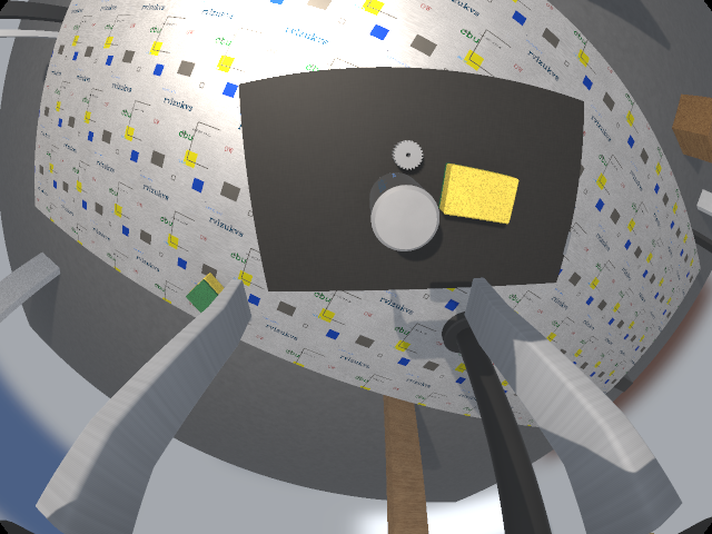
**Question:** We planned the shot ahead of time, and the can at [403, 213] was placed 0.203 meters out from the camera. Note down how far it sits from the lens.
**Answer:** The camera is 0.203 meters from the can at [403, 213].

